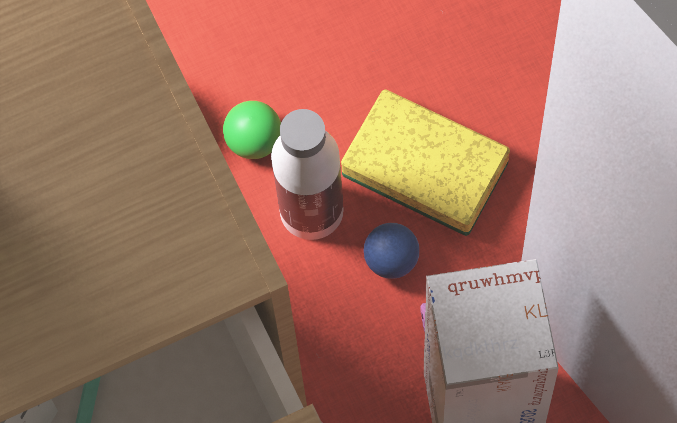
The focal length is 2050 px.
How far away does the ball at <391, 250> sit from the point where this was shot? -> 1.43 meters
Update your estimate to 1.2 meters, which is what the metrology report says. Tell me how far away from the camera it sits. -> 1.2 meters
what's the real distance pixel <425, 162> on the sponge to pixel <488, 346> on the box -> 0.22 meters
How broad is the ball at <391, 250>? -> 0.03 meters
